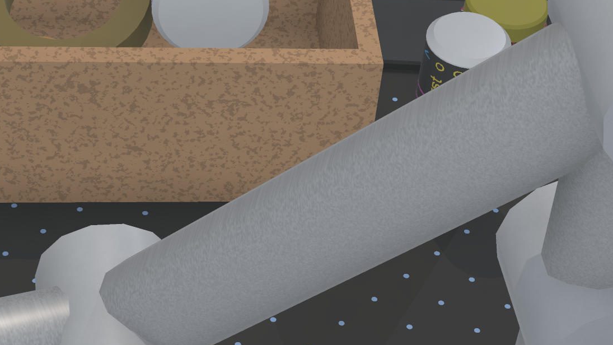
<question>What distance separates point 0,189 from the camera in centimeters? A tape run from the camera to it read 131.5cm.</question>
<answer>131.5</answer>
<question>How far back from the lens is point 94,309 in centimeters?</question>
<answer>106.8</answer>
